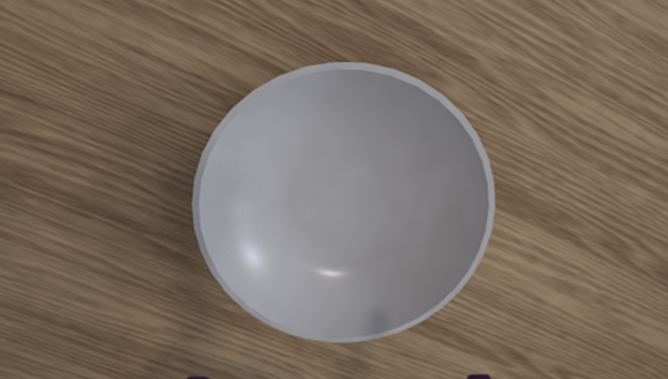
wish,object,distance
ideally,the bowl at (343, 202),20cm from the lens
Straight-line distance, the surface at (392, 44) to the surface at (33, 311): 24.4cm.
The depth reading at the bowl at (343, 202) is 27.3cm.
